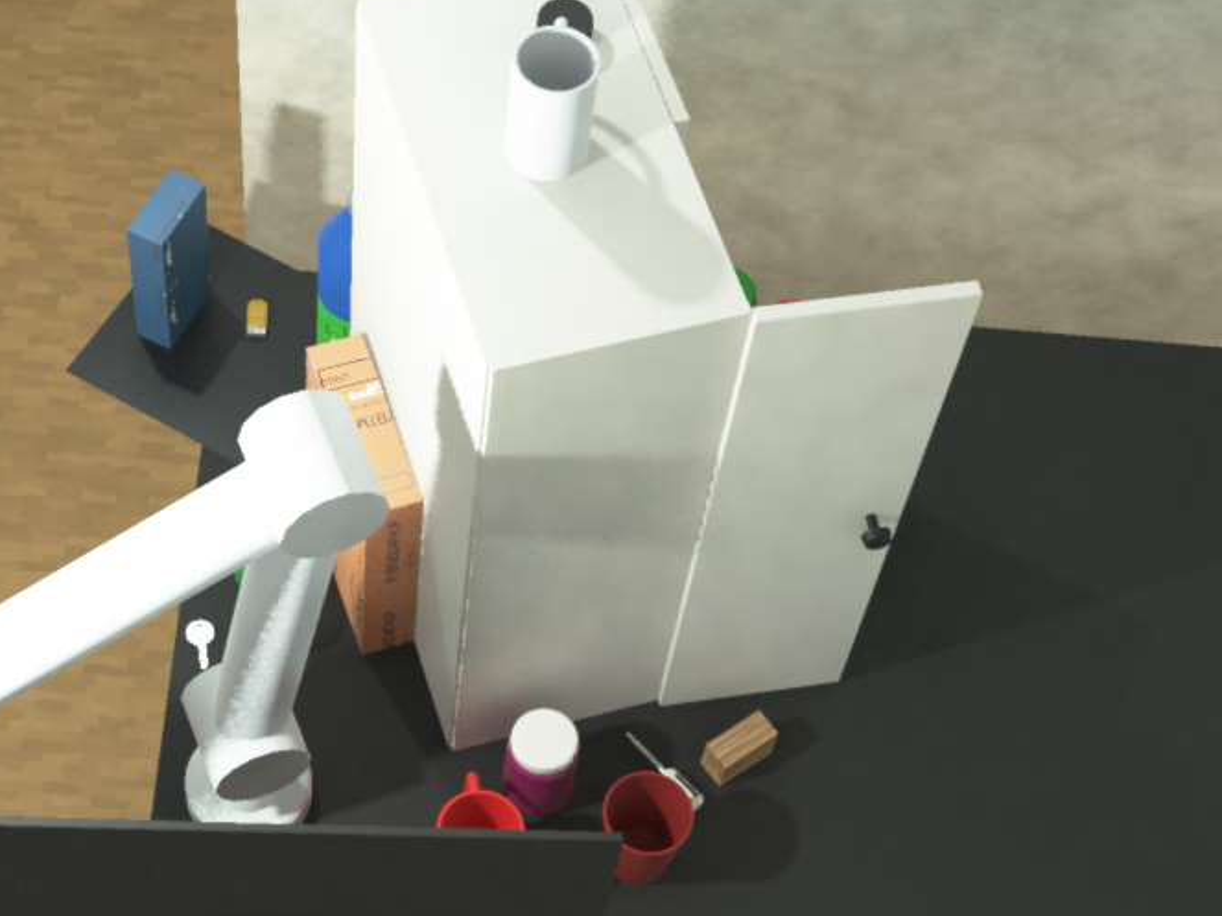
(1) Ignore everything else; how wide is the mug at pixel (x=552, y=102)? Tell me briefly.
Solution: The span of the mug at pixel (x=552, y=102) from edge to edge is 0.07 meters.
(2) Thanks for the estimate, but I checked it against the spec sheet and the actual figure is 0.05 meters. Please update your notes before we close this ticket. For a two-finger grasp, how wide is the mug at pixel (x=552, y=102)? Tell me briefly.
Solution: Width-wise, the mug at pixel (x=552, y=102) comes in at 0.05 meters.
